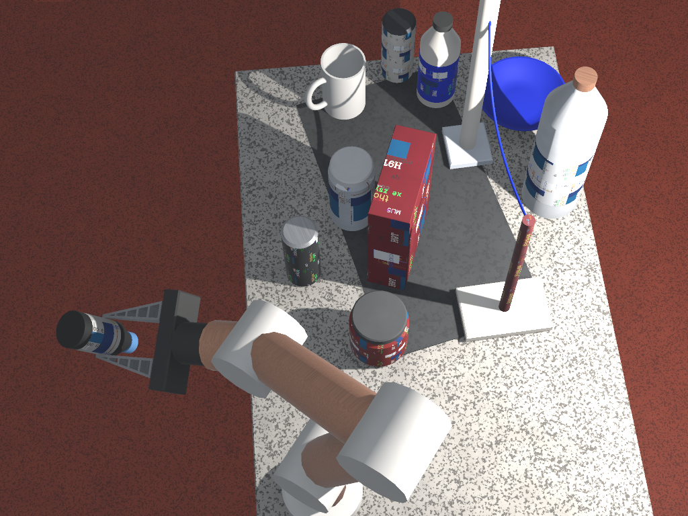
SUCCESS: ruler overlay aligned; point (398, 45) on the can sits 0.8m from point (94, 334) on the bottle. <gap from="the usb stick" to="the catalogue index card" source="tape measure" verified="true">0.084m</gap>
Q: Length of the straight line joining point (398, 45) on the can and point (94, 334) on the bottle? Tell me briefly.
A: Based on your figure, 0.8m.
